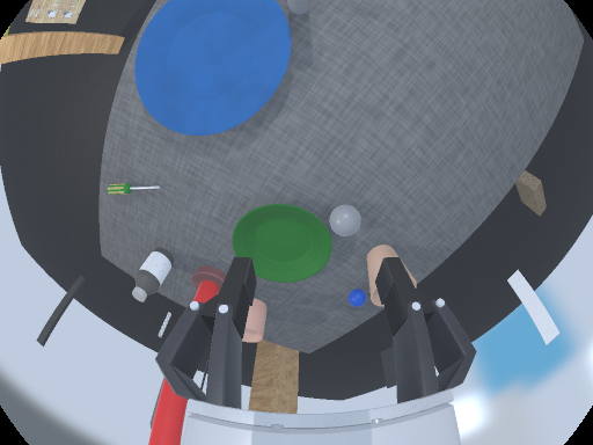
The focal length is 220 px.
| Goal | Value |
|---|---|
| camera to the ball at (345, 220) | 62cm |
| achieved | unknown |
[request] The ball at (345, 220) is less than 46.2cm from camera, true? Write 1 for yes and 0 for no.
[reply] 1
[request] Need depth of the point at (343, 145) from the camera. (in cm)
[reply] Its depth is about 28.7cm.
